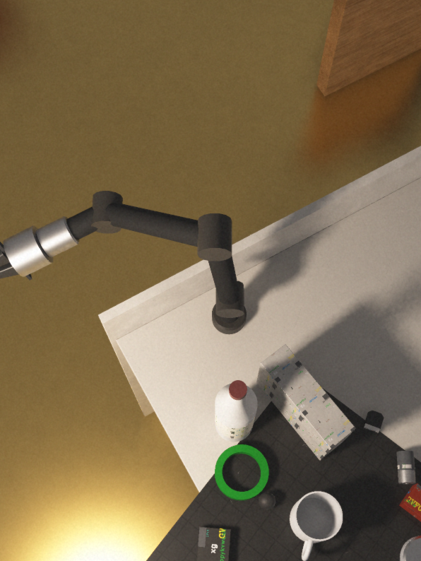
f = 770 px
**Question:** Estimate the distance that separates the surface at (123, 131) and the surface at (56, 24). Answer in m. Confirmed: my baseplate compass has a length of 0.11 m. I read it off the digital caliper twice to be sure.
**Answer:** roughly 0.53 m

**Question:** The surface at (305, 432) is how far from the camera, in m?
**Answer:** roughly 1.45 m

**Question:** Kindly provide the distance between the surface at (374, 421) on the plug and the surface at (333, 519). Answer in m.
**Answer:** roughly 0.21 m

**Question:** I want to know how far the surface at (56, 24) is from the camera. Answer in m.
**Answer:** roughly 2.87 m

